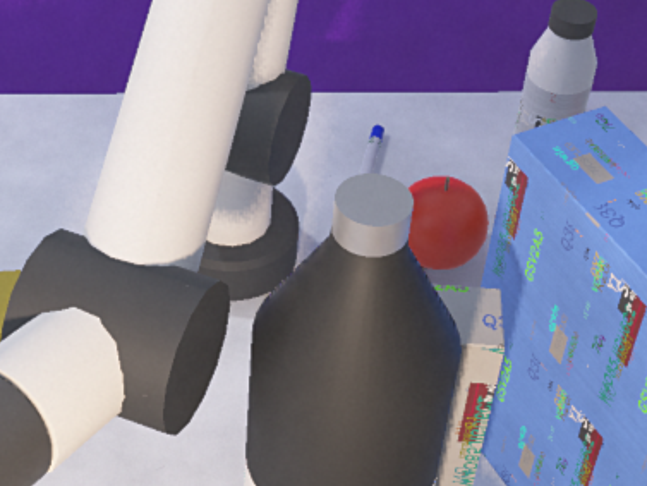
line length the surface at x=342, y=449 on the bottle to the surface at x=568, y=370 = 198 mm
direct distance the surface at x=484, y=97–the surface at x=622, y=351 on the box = 442 mm
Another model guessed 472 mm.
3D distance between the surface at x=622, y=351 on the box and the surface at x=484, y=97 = 442 mm
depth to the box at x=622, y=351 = 711 mm
